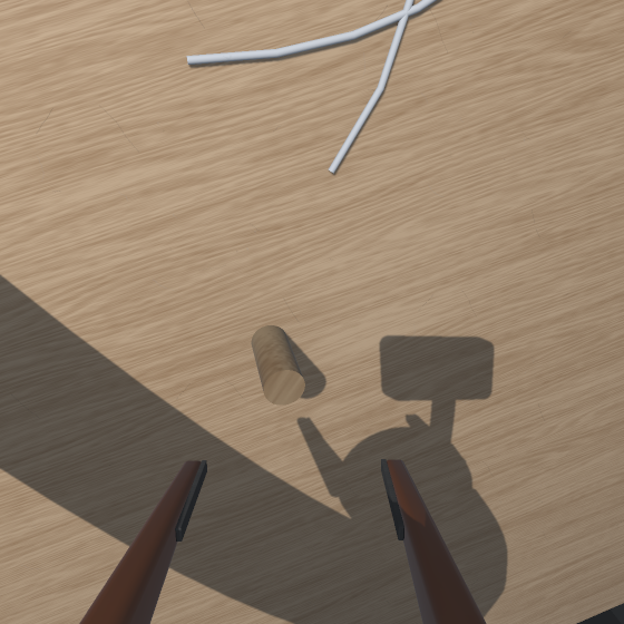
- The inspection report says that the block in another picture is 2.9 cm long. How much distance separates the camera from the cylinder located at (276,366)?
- 27.1 cm
